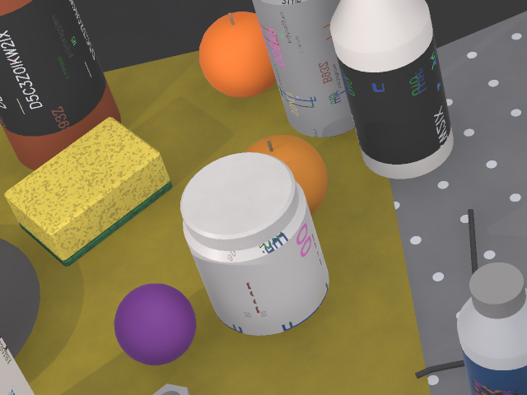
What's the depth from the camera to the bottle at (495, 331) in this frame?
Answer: around 807 millimeters
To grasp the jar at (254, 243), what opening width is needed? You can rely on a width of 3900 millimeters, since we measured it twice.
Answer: Roughly 79 millimeters. The 3900 millimeters figure must have the wrong number or unit.
